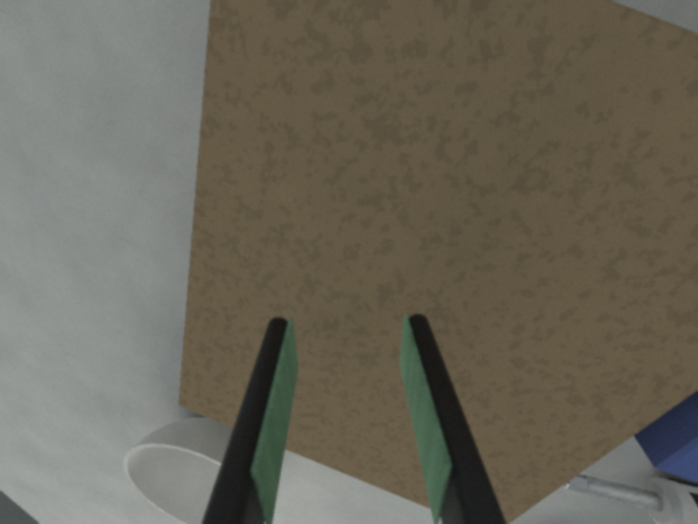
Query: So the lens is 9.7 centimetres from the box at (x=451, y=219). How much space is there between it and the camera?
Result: 9.7 centimetres.
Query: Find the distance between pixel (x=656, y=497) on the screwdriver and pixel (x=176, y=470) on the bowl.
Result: Approx. 31.1 centimetres.
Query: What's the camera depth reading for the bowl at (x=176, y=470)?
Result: Approx. 24.4 centimetres.
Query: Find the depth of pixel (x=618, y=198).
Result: Approx. 8.6 centimetres.
